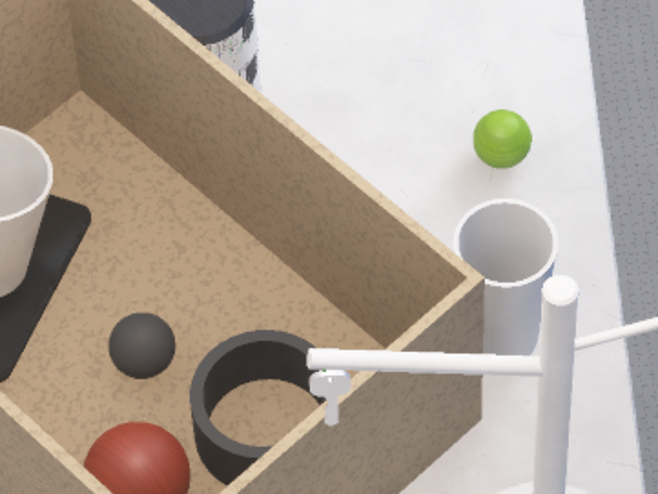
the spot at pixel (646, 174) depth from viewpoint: 3.11 metres.
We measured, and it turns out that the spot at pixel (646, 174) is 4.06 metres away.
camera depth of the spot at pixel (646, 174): 4.06 metres.
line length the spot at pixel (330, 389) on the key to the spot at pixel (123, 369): 0.39 metres.
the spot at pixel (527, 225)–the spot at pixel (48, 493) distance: 0.46 metres.
